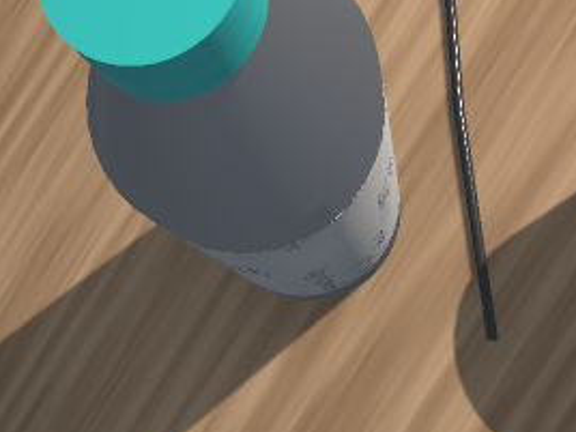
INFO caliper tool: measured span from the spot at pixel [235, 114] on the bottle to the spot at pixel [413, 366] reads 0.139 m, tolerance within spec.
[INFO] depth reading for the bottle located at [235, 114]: 0.126 m
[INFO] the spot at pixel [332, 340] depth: 0.246 m
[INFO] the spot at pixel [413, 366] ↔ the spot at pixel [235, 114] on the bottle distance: 0.139 m
